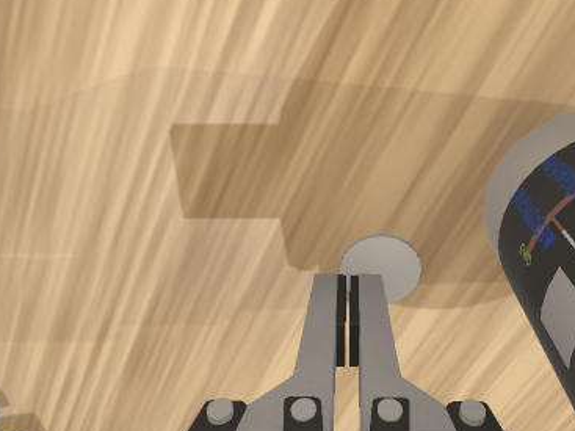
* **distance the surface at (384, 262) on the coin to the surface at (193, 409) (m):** 0.08
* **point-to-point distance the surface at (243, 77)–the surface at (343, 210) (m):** 0.04
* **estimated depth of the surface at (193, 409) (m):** 0.16
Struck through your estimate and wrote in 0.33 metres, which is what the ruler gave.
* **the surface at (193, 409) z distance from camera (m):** 0.33
